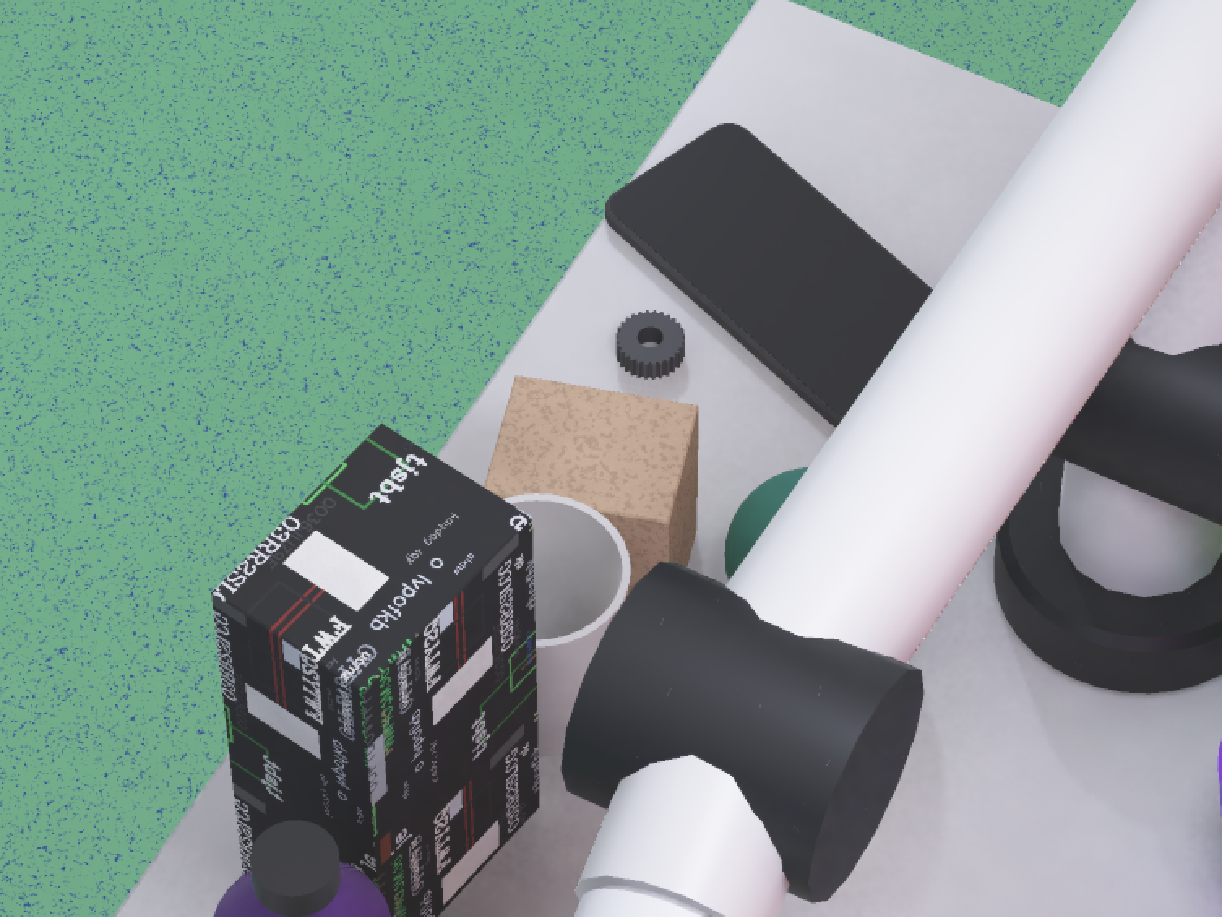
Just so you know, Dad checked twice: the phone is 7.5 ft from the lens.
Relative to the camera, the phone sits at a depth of 7.5 ft.
